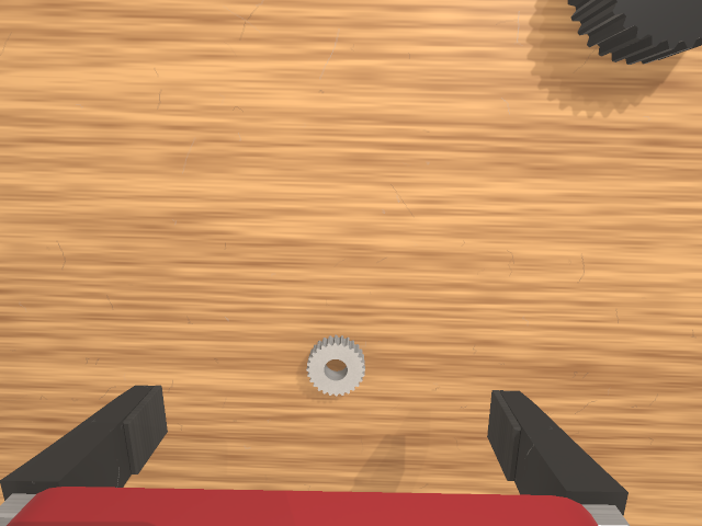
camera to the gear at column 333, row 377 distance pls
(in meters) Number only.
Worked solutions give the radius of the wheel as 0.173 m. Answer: 0.17
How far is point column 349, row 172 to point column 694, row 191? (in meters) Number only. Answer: 0.131
